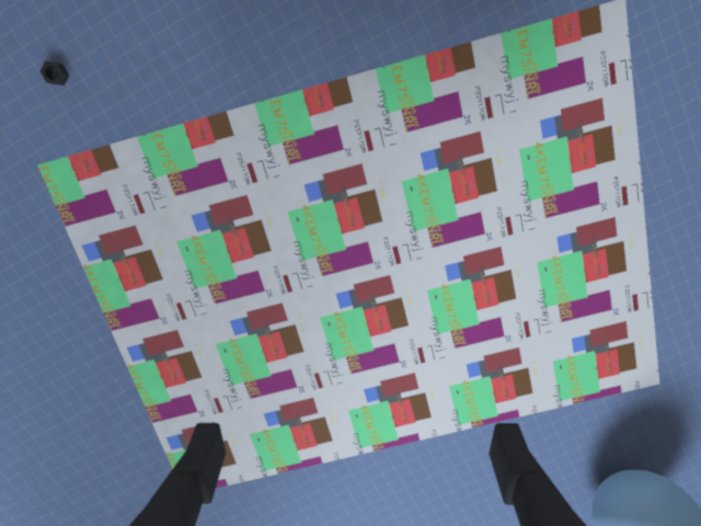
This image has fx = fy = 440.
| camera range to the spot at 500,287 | 24.3 cm |
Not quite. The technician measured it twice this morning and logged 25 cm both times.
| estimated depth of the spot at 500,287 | 25 cm |
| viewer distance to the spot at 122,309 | 25 cm |
